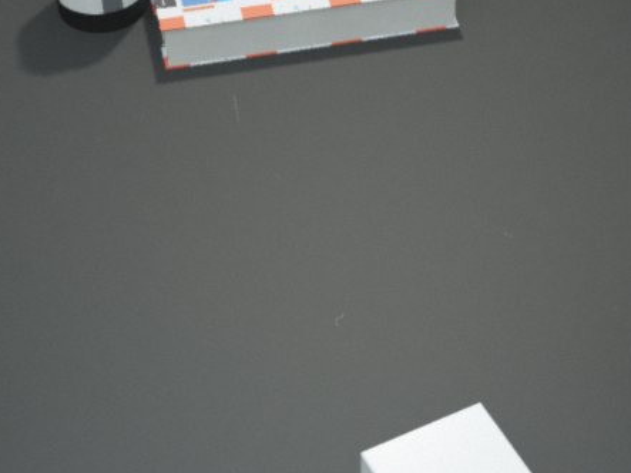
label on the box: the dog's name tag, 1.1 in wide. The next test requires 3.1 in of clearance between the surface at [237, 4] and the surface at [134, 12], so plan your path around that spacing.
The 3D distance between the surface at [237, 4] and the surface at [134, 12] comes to 2.8 in.
